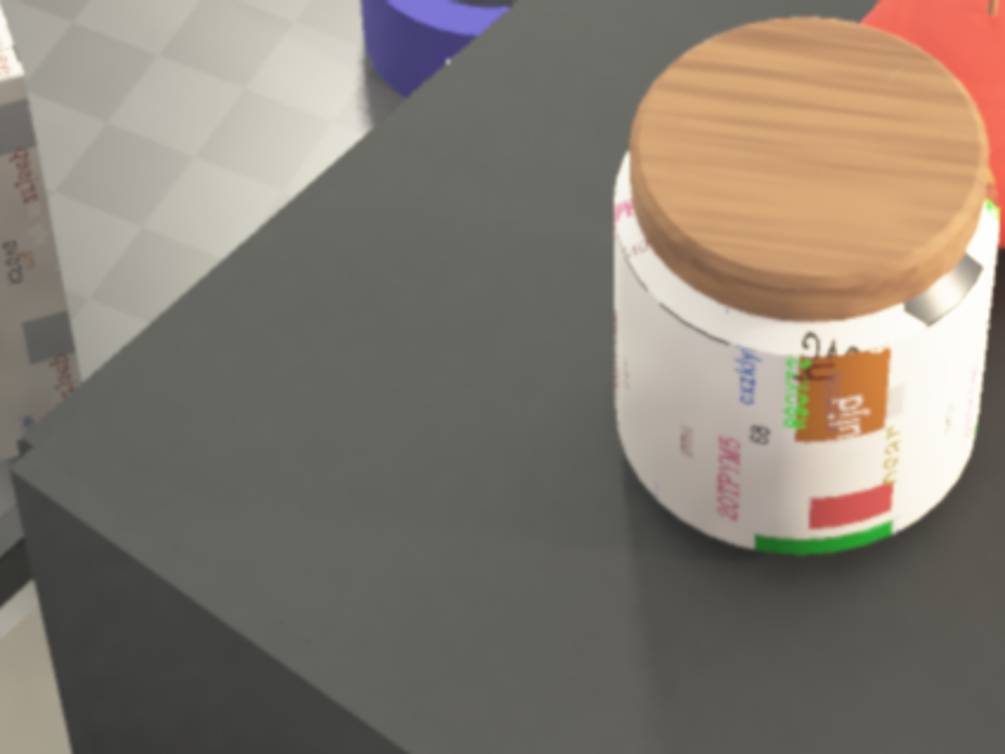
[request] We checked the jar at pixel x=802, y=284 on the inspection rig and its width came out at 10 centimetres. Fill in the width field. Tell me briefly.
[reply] In reality, the jar at pixel x=802, y=284 is 10 centimetres wide.
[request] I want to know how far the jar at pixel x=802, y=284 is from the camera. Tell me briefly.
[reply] The distance between the lens and the jar at pixel x=802, y=284 is 103 centimetres.
